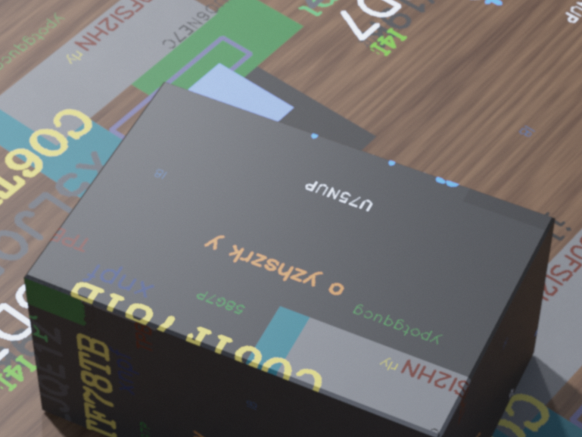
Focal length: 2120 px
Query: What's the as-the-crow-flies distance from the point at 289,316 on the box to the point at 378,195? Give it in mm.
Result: 47 mm
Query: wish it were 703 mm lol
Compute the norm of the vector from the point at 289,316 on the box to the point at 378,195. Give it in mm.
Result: 47 mm
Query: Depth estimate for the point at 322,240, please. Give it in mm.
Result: 550 mm
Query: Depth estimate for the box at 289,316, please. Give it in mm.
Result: 533 mm
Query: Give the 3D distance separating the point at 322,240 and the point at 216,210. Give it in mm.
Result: 30 mm
